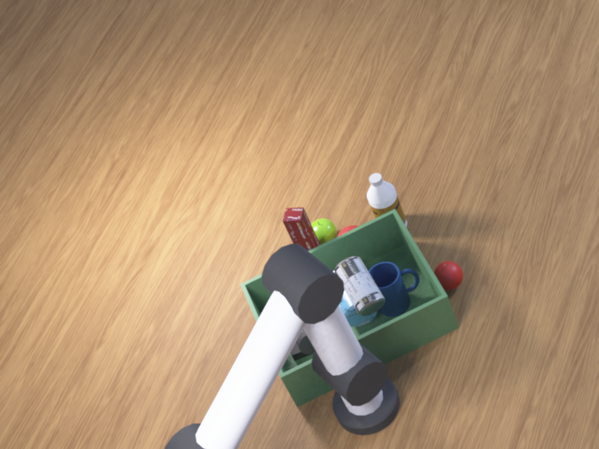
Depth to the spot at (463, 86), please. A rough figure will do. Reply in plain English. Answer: Maybe 3.2 meters.
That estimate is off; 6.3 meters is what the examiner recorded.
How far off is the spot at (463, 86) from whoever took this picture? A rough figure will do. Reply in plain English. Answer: It's 6.3 meters away.
